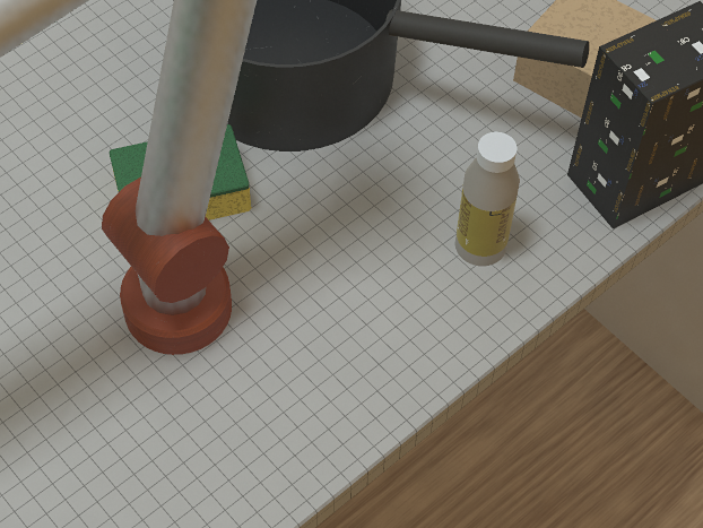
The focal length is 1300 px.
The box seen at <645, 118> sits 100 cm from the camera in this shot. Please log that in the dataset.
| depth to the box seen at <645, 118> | 100 cm |
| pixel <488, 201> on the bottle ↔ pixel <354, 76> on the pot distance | 17 cm |
